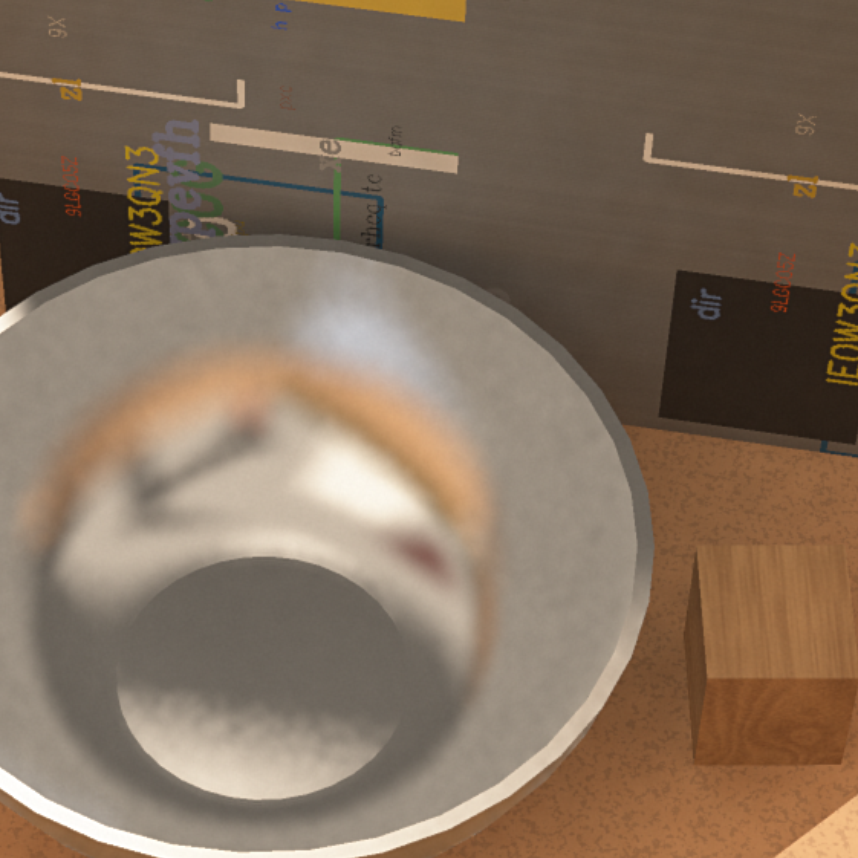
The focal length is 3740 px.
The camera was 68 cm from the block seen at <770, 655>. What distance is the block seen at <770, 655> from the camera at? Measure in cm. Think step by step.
Depth ≈ 68.0 cm, as given
Answer: 68.0 cm
